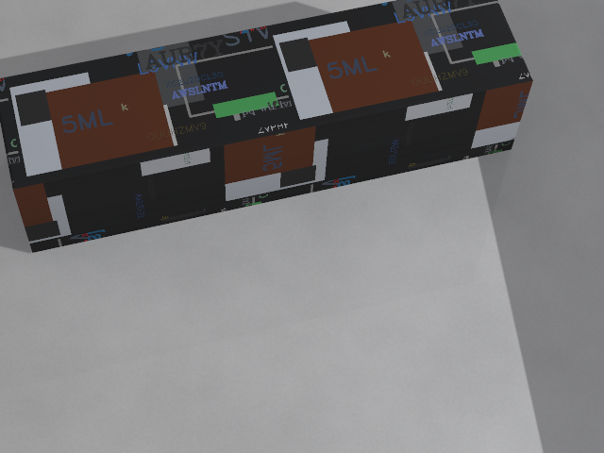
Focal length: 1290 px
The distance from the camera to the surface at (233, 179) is 43.7 centimetres.
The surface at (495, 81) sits 43.2 centimetres from the camera.
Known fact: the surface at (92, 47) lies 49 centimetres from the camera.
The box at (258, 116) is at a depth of 42.4 centimetres.
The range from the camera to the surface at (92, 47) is 49 centimetres.
